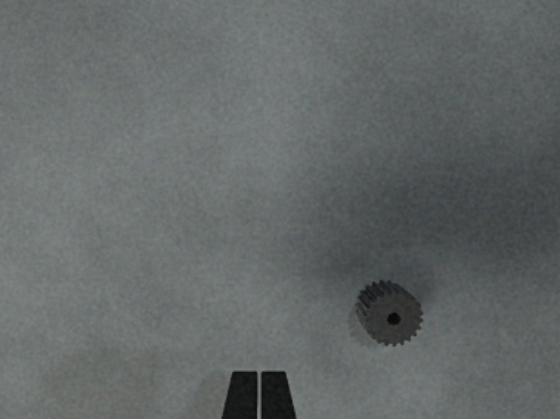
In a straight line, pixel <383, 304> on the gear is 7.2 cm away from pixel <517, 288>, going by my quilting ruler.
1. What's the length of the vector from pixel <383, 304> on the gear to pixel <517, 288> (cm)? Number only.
7.2
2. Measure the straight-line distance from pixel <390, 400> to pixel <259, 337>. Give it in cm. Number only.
7.6
